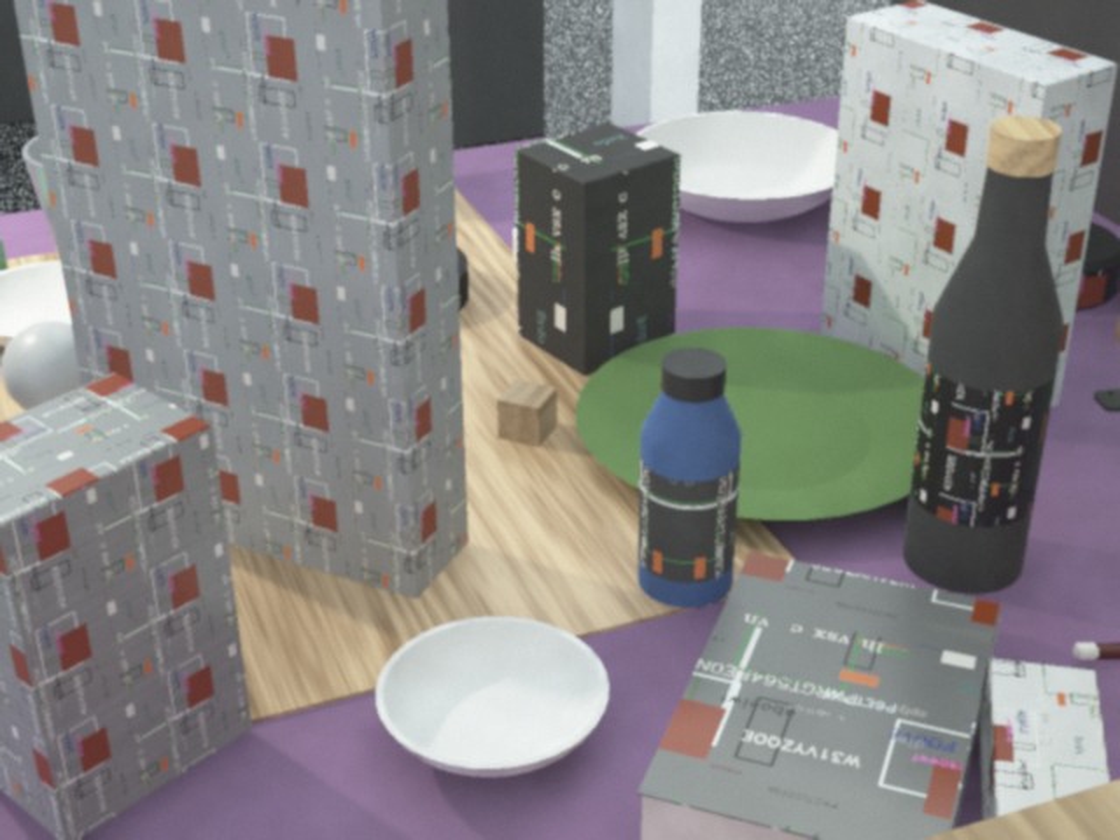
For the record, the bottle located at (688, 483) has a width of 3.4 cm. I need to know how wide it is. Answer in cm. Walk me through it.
True size ≈ 3.4 cm (given)
No estimate is needed, so the answer is 3.4 cm.
